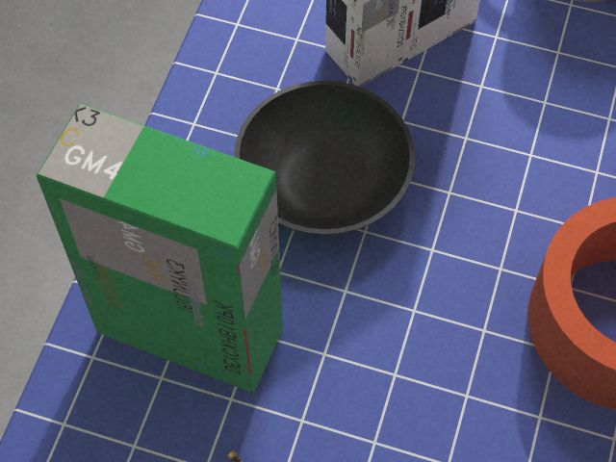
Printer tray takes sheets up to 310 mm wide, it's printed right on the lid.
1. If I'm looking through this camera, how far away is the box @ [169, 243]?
Roughly 507 mm.
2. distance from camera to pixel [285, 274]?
665 mm, roughly.
